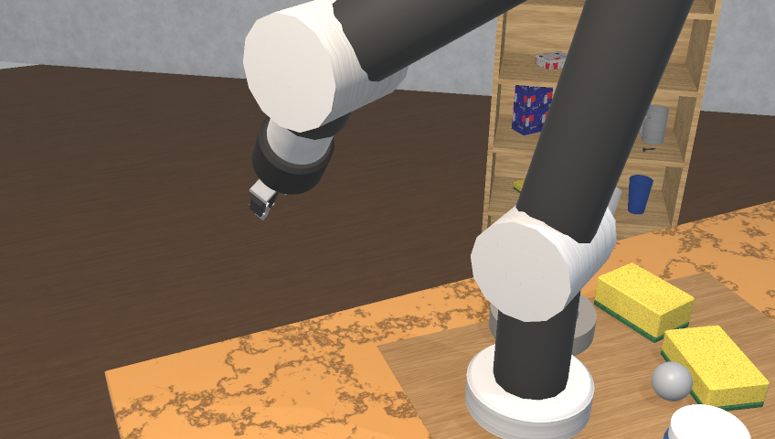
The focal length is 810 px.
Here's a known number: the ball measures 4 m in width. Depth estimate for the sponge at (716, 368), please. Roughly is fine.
78 cm

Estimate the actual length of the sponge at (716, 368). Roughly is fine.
10 cm

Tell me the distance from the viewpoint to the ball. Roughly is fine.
77 cm

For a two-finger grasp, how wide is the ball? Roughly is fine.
It looks closer to 4 cm, so I'd double-check that 4 m.

